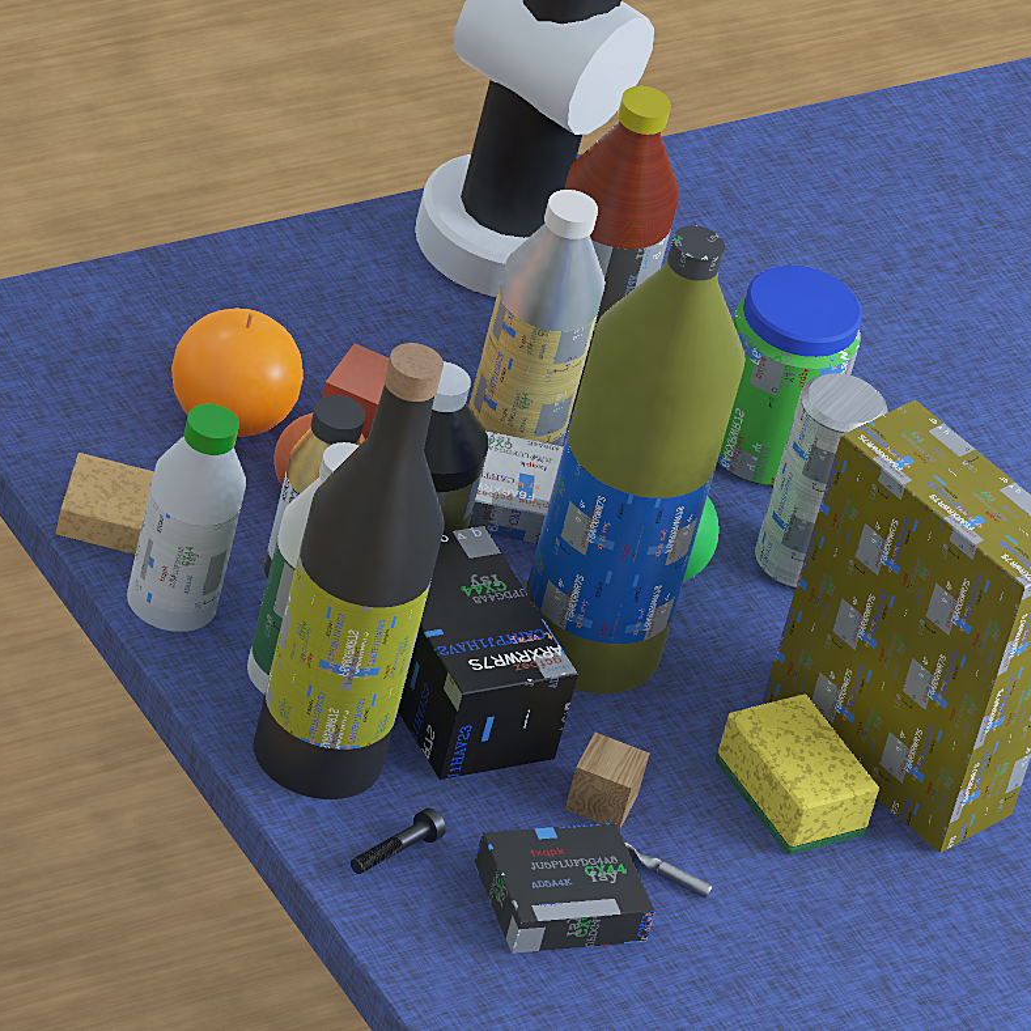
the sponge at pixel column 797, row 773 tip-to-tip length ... 10 centimetres.
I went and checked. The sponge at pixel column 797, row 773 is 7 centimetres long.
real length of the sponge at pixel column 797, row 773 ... 7 centimetres.
